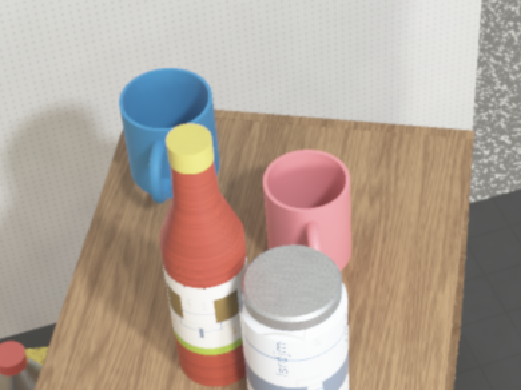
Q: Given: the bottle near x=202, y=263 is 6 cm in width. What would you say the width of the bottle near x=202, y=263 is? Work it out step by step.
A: Real span = 6.0 cm (as stated)
Answer: 6.0 cm
